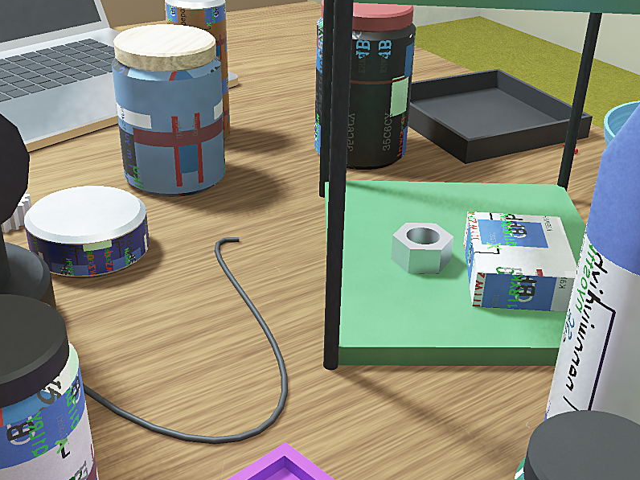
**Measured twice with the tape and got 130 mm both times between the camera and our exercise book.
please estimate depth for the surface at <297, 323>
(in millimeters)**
About 571 mm.

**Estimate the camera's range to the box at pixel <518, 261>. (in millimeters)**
It's about 563 mm away.

